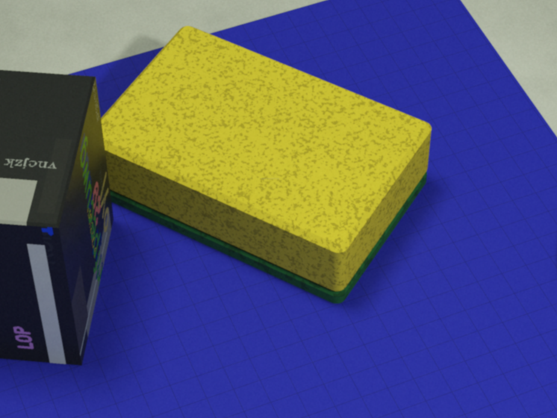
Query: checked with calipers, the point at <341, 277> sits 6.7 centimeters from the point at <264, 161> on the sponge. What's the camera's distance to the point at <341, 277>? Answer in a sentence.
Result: Seen from the camera, the point at <341, 277> lies at a depth of 76.1 centimeters.
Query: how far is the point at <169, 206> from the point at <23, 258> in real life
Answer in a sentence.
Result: The point at <23, 258> and the point at <169, 206> are 11.2 centimeters apart.
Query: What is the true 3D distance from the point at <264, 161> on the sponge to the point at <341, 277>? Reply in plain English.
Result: Straight-line distance, the point at <264, 161> on the sponge to the point at <341, 277>: 6.7 centimeters.
